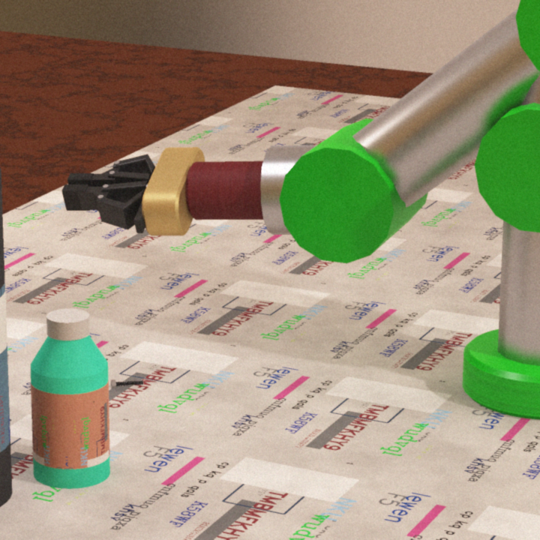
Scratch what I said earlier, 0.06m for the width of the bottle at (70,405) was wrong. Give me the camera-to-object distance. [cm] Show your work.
Actual size ≈ 5.4 cm
Edge pixels: (31, 399), (108, 397)
Size in the image = √((108 − 31)² + (399 − 397)²) = 77 px
Focal length ≈ 2070 px
Distance from the camera = focal length × actual size / size in the image = 2070 × 5.4 / 77 = 145.2 cm
